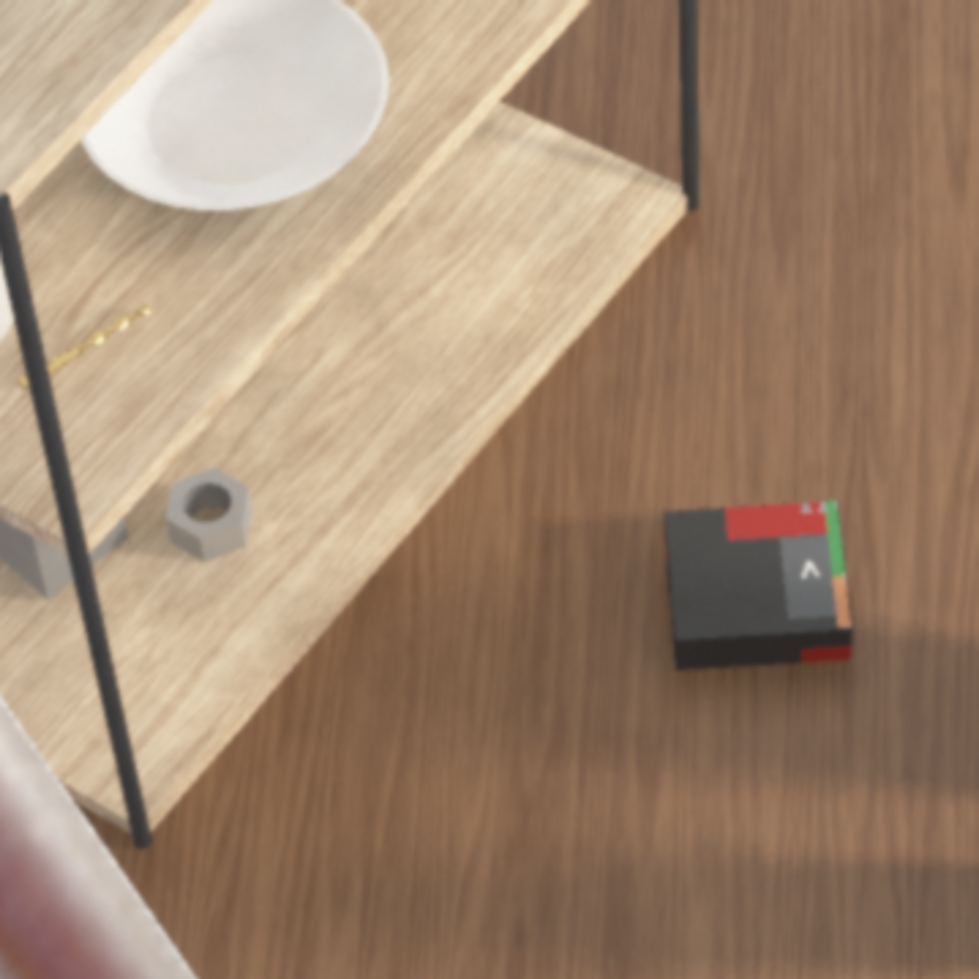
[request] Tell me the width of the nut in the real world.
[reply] 0.04 meters
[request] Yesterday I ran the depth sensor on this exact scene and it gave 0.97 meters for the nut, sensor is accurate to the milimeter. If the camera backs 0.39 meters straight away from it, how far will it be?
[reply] 1.36 meters
